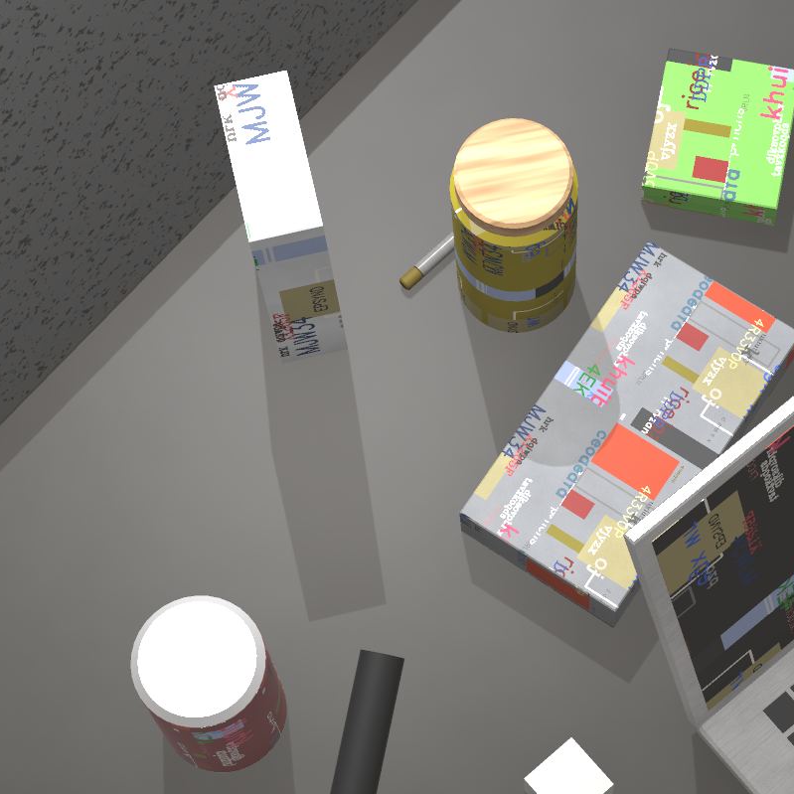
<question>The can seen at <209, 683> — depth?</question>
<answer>Along the camera's viewing axis, the can seen at <209, 683> is 1.33m out.</answer>
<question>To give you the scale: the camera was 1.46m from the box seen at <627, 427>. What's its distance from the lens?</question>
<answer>The camera is separated from the box seen at <627, 427> by 1.46m.</answer>
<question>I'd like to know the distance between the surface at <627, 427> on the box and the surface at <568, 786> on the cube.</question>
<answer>The segment joining the surface at <627, 427> on the box and the surface at <568, 786> on the cube has a length of 0.2m.</answer>
